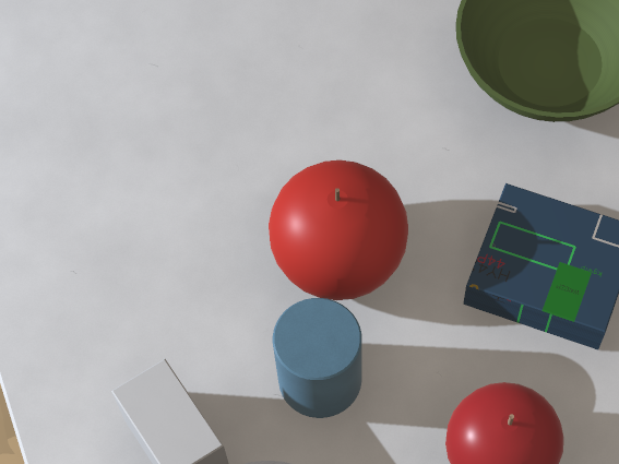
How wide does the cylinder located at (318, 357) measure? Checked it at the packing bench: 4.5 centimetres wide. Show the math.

Physical size ~ 4.5 cm, as given
Answer: 4.5 cm
